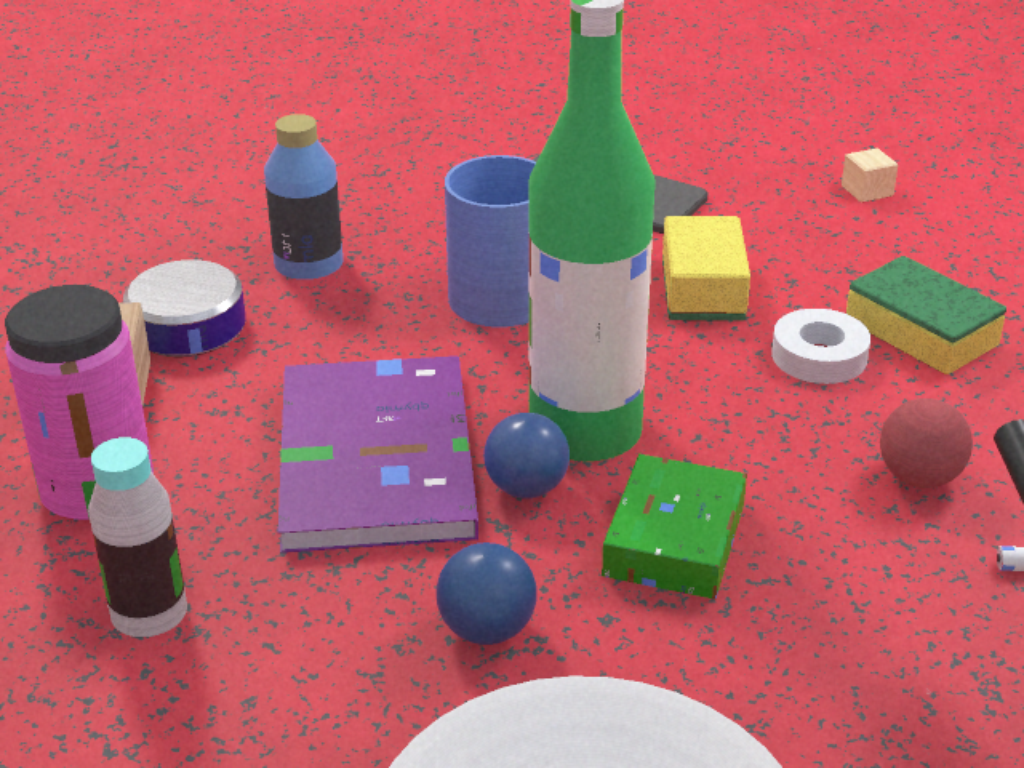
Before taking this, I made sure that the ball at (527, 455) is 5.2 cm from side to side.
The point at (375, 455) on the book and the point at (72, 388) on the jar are 19.4 cm apart.
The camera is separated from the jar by 91.3 cm.
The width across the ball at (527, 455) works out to 5.2 cm.
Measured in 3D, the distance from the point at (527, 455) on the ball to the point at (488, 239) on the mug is 21.1 cm.
